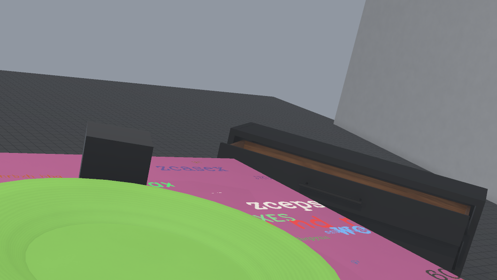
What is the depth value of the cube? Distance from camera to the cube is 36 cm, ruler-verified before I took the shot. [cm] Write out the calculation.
Distance = 36.0 cm (as stated)
No estimate is needed, so the answer is 36.0 cm.
